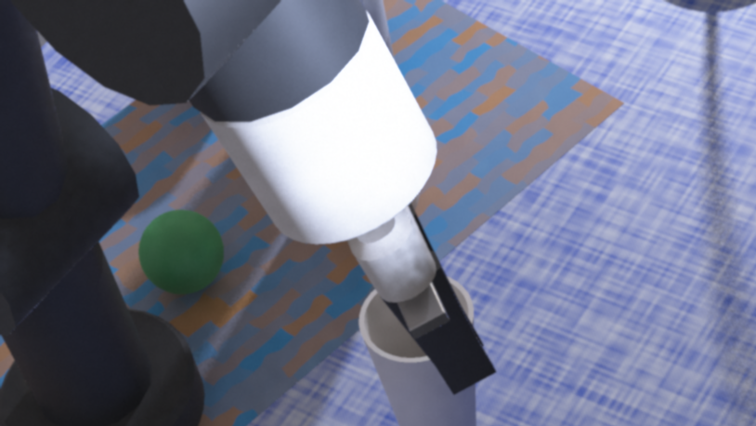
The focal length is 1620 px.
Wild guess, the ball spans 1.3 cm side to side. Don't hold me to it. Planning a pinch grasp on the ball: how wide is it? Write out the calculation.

Distance from the camera ≈ 107.0 cm
Endpoints: (138, 251), (223, 251)
Size in pixels = 223 − 138 = 85 px
True size = distance from the camera × size in pixels ÷ focal length = 107.0 × 85 ÷ 1620 = 5.6 cm
